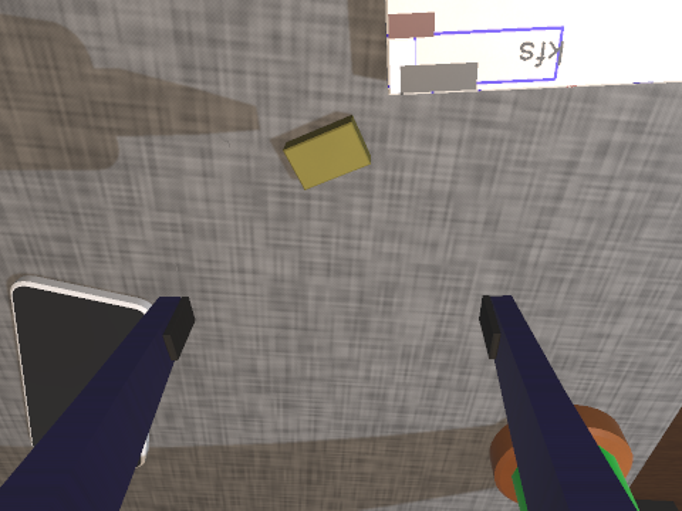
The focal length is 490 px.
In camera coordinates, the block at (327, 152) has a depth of 21.1 cm.
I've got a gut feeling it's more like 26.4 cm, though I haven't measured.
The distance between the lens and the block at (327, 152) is 21.1 cm.
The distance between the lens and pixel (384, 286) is 26.2 cm.
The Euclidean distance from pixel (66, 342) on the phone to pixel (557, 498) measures 28 cm.
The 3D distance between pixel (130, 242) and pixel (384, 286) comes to 13 cm.
